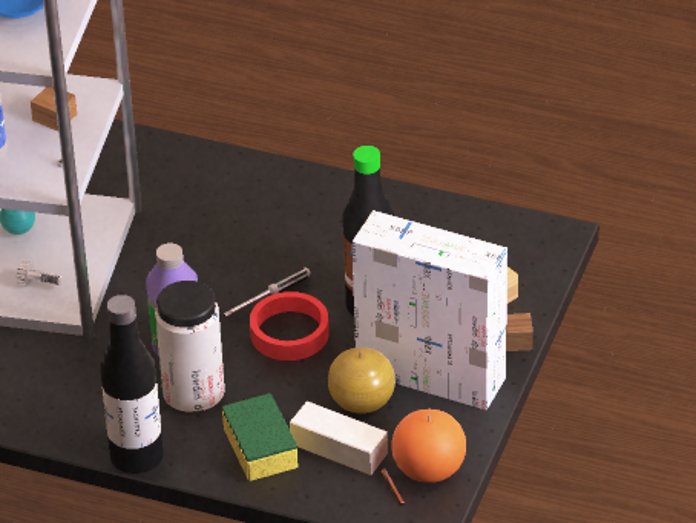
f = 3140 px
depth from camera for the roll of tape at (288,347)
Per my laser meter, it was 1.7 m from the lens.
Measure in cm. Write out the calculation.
Depth = 170.0 cm, as given
No estimate is needed, so the answer is 170.0 cm.
